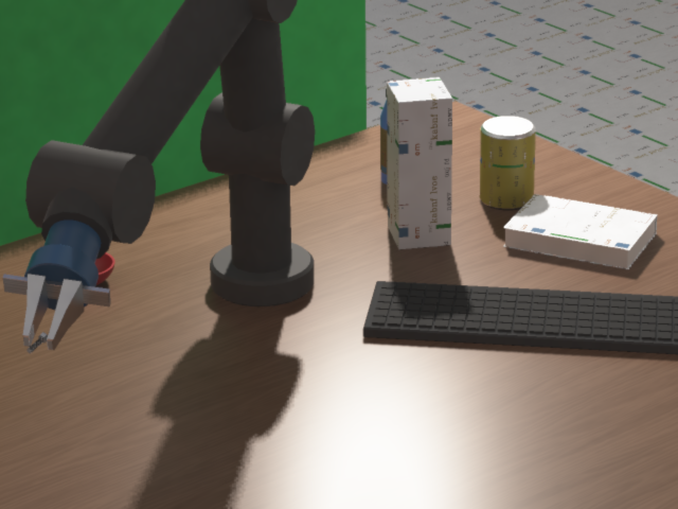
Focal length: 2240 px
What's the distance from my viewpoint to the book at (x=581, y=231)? 2.9 metres
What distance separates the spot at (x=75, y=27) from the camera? 3.19 metres
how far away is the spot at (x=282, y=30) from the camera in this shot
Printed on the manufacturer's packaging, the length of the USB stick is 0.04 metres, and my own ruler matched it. 3.43 metres
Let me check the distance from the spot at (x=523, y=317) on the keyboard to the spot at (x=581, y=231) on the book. 0.24 metres
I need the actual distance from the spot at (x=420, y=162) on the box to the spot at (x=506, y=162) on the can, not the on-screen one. 0.17 metres
